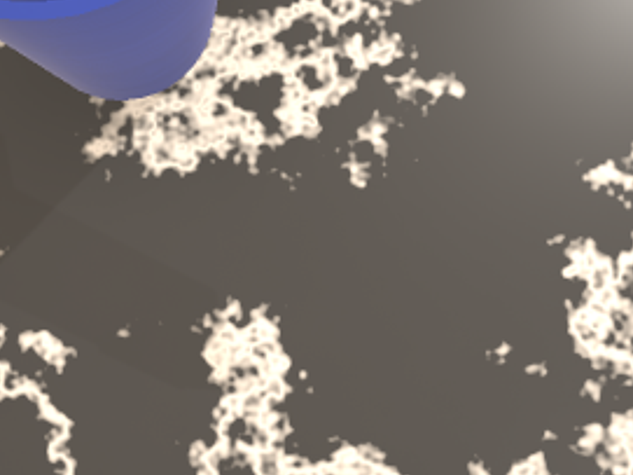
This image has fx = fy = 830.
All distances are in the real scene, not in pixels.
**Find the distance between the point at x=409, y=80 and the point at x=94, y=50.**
9.4 cm.

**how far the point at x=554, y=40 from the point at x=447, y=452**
10.7 cm.

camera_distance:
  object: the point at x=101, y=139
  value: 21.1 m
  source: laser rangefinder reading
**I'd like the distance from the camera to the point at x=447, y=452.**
21 cm.

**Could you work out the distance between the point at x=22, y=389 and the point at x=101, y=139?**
6.8 cm.

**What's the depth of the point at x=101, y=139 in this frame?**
21.1 m can't be right. It looks like about 21.1 cm.

